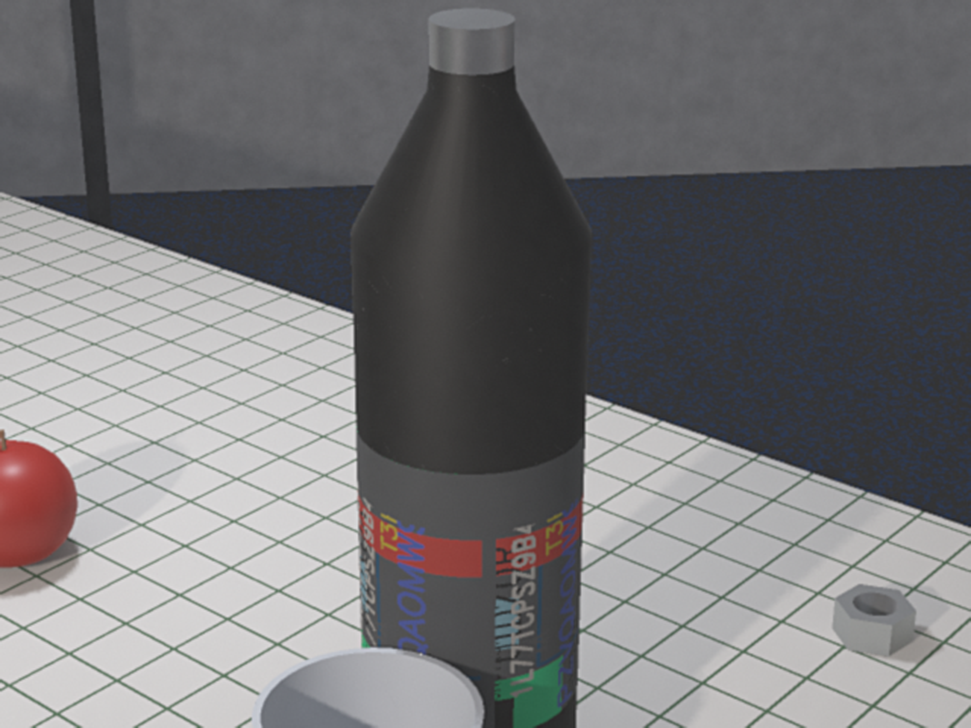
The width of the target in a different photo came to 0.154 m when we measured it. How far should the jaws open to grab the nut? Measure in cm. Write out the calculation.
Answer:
Distance ≈ 85.1 cm
Edges: (834, 613), (913, 626)
Size in the image = √((913 − 834)² + (626 − 613)²) = 80 px
Focal length ≈ 1860 px
Physical size = distance × size in the image / focal length = 85.1 × 80 / 1860 = 3.7 cm
